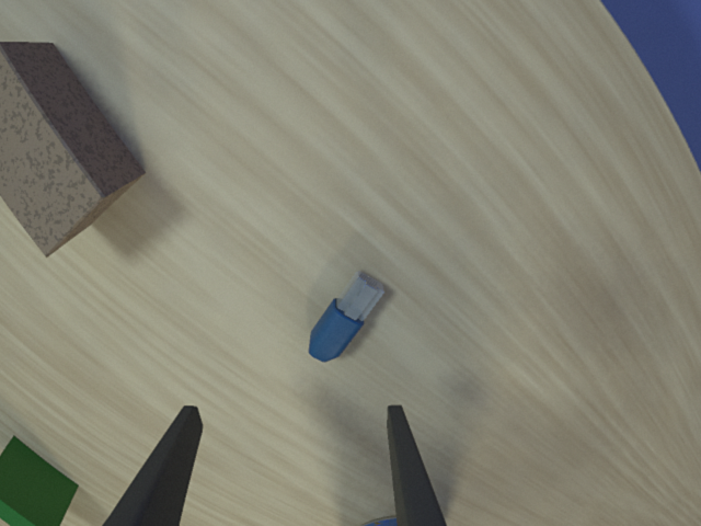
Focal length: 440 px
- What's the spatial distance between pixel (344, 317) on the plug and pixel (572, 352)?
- 0.12 metres
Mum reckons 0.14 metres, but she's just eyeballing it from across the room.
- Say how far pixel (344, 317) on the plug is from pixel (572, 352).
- 0.12 metres
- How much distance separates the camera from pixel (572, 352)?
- 0.19 metres
